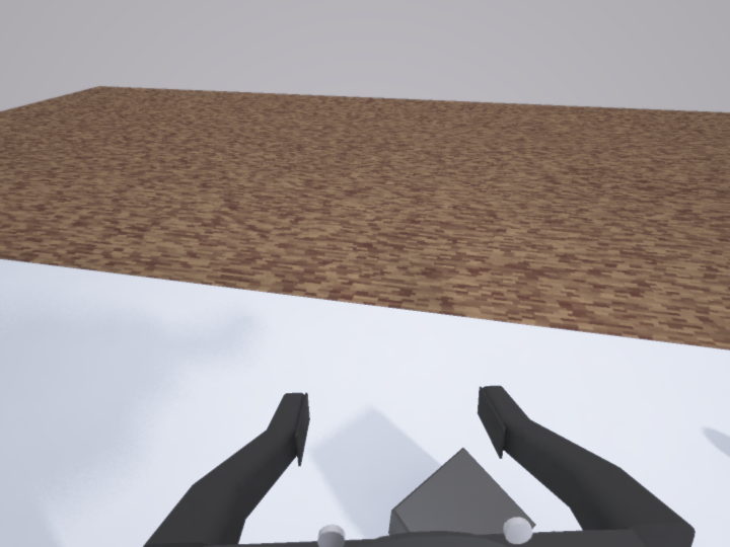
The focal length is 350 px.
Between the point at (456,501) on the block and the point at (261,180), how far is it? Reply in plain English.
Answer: A string stretched from the point at (456,501) on the block to the point at (261,180) would measure 237.1 centimetres.
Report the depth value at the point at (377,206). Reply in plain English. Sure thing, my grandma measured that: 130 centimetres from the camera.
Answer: Along the camera's viewing axis, the point at (377,206) is 130 centimetres out.
